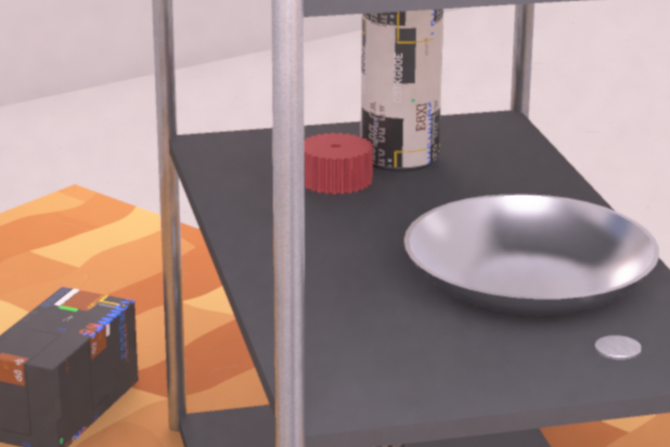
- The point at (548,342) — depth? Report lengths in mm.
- 959 millimetres
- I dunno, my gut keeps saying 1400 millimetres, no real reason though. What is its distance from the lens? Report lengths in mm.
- 959 millimetres
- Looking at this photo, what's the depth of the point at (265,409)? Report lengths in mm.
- 1338 millimetres
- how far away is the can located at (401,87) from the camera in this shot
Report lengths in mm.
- 1154 millimetres
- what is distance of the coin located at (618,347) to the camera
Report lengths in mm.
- 949 millimetres
